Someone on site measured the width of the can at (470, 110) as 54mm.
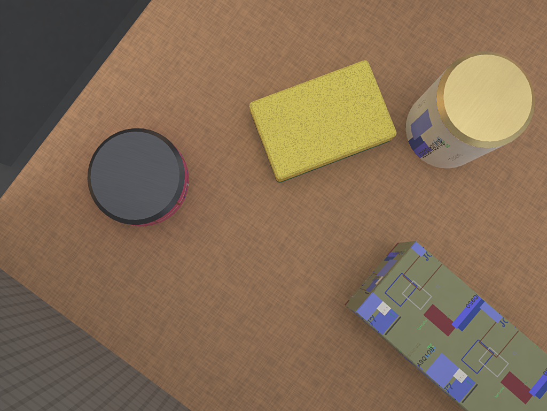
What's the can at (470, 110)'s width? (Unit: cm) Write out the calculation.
Actual size: about 5.4 cm (as stated)
Answer: 5.4 cm
